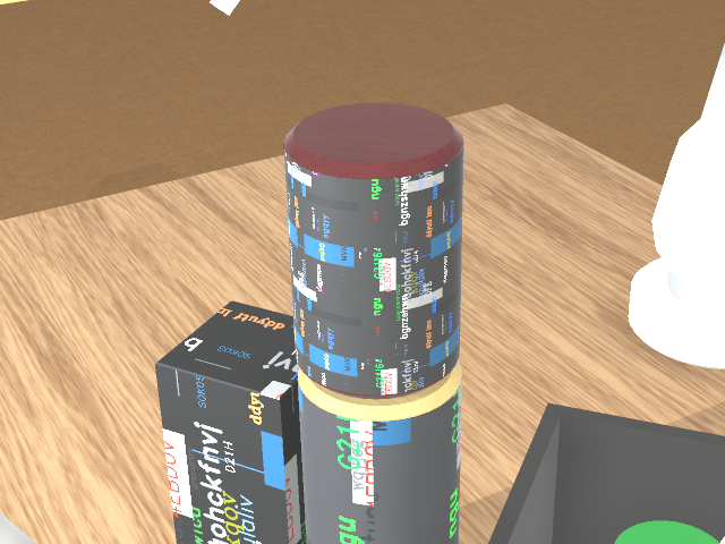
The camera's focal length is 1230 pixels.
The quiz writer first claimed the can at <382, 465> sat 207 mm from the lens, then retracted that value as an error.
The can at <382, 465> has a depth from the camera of 536 mm.
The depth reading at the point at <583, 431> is 689 mm.
